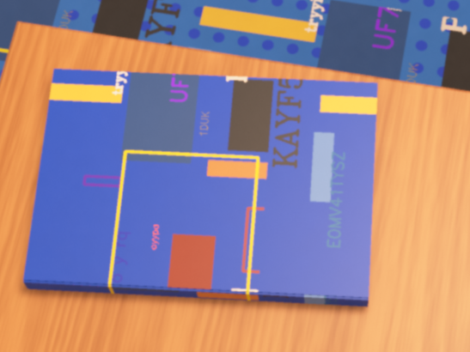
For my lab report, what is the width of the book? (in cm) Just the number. 11.8
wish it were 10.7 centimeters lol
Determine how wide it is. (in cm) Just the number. 11.8
